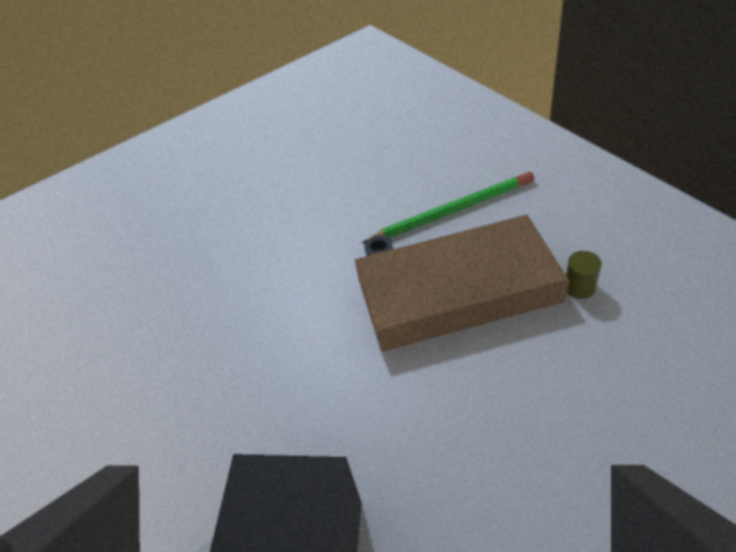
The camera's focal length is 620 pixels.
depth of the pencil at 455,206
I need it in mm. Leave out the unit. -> 457
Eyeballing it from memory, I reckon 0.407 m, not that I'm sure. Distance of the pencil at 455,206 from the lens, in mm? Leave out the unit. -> 457
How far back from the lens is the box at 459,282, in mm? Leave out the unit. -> 387
